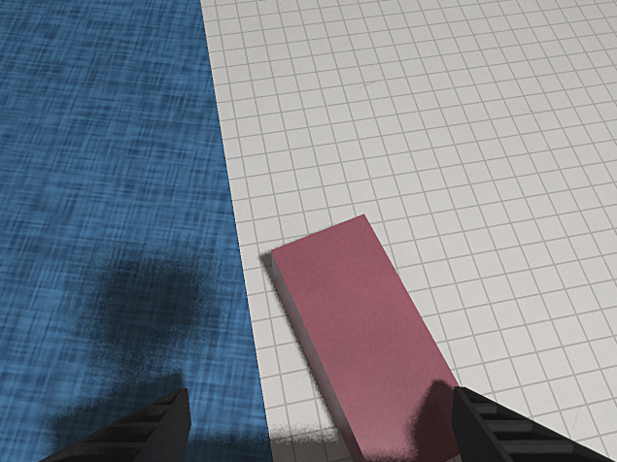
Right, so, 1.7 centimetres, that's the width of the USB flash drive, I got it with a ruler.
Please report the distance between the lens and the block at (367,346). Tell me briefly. Around 16.5 centimetres.
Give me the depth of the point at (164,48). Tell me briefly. Somewhere near 26.4 centimetres.
